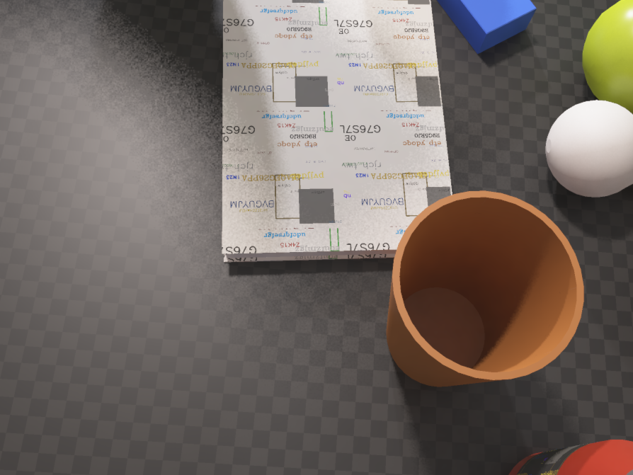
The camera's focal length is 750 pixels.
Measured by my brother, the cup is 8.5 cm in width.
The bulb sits 42.5 cm from the camera.
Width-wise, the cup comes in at 8.5 cm.
